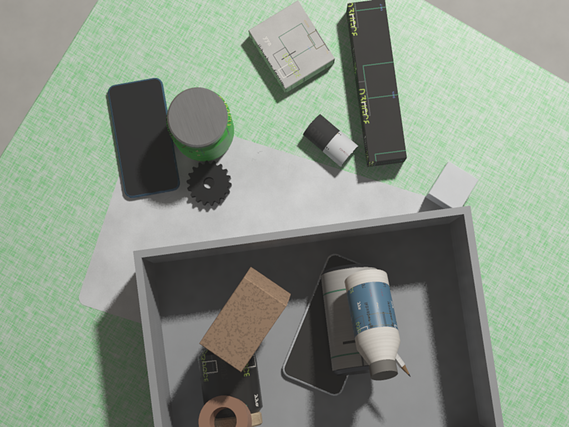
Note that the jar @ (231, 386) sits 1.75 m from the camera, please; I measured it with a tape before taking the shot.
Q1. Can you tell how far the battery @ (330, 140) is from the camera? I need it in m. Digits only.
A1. 1.84

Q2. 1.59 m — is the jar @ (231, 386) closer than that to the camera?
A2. no

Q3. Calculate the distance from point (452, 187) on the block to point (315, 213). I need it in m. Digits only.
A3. 0.23

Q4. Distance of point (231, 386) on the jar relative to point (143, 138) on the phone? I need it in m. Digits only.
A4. 0.44

